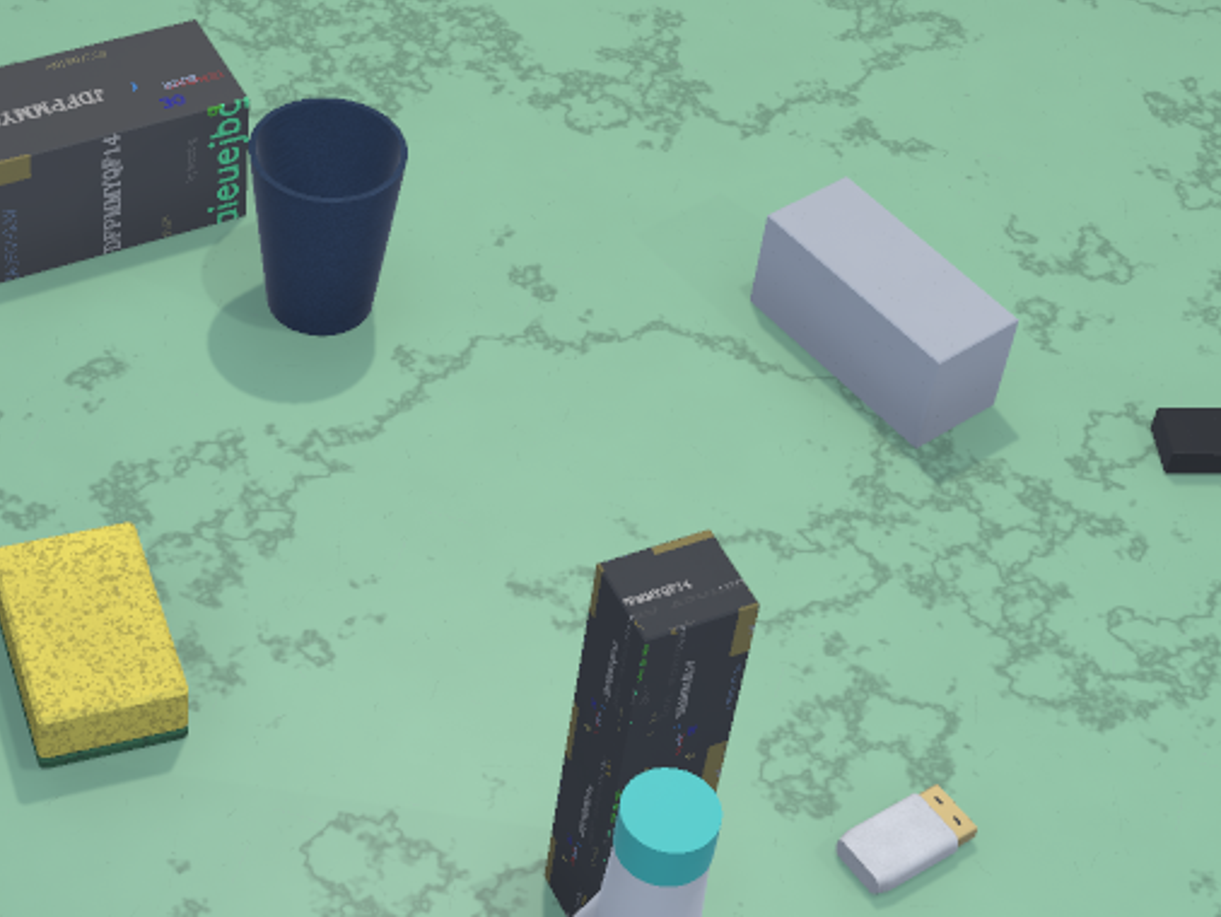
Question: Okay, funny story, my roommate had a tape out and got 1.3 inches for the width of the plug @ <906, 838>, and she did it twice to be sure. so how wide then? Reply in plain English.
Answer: 1.3 inches

